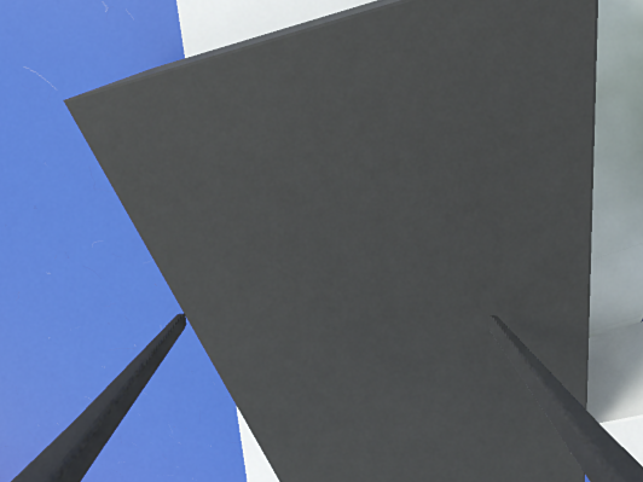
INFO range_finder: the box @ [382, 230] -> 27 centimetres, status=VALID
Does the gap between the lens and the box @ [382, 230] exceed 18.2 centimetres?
yep
